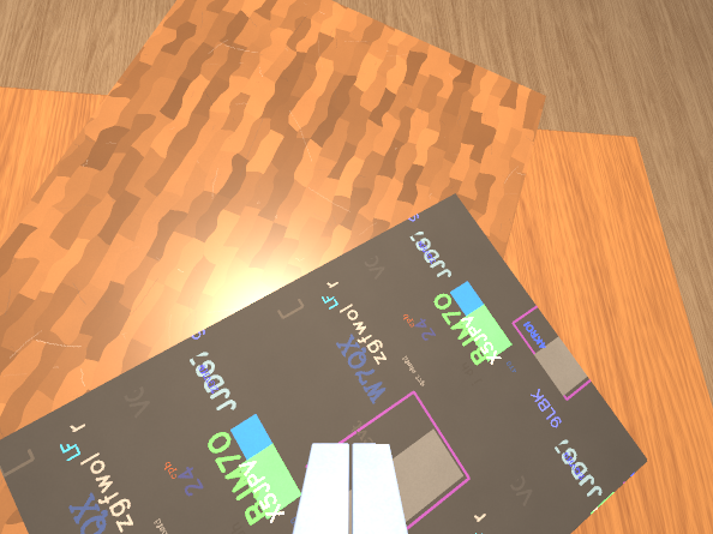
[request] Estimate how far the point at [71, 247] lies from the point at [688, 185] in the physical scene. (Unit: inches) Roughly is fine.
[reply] approximately 59 inches
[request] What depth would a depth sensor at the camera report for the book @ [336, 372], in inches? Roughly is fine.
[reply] approximately 9 inches
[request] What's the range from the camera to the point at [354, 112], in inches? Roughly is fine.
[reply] approximately 12 inches
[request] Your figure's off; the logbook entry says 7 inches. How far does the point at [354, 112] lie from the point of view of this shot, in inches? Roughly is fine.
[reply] 7 inches
